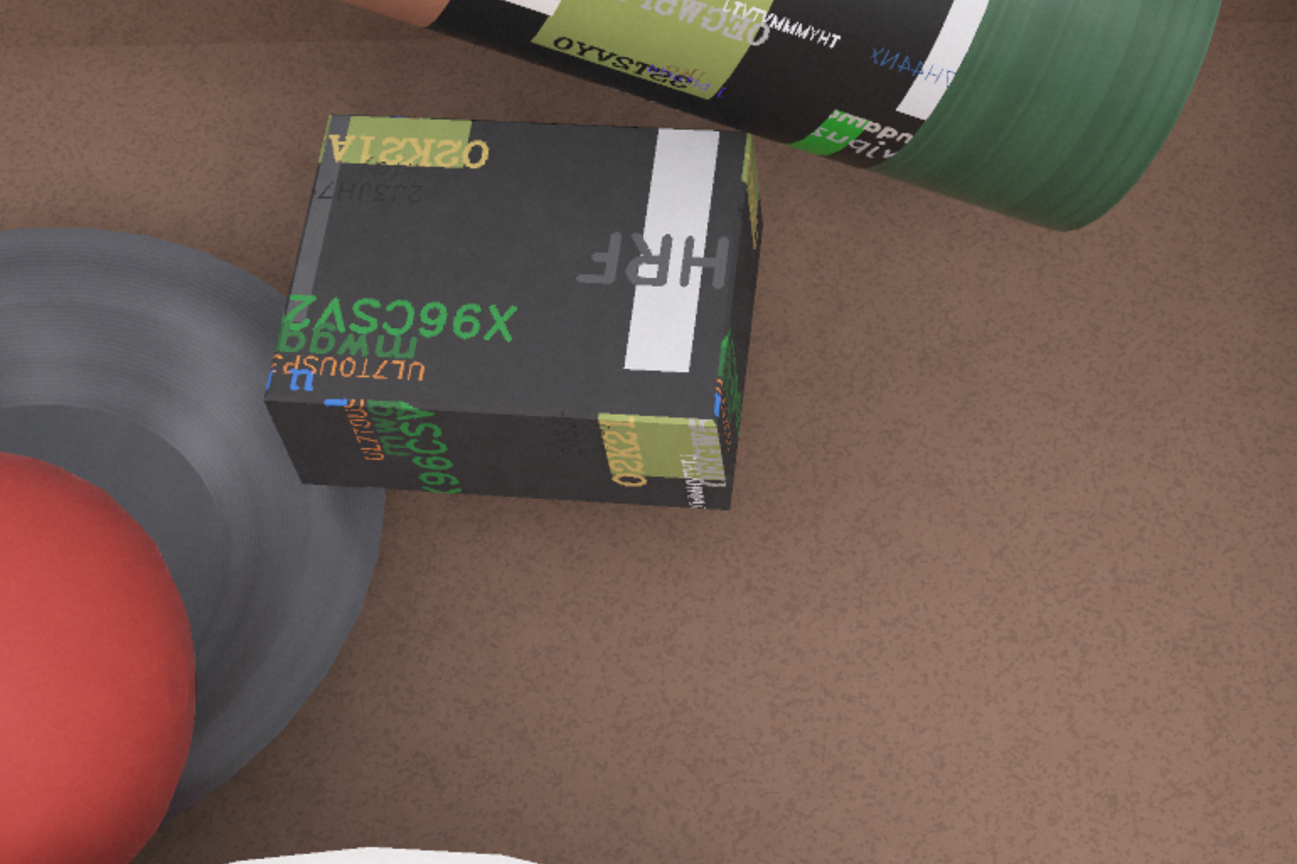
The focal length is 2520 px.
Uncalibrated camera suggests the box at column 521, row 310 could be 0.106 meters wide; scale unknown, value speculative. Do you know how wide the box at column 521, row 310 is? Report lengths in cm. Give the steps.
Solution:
Depth ≈ 44.5 cm
Opposite edges: (288, 293), (750, 321)
Span in pixels = √((750 - 288)² + (321 - 293)²) = 463 px
Real span = depth × span in pixels / focal length = 44.5 × 463 / 2520 = 8.2 cm
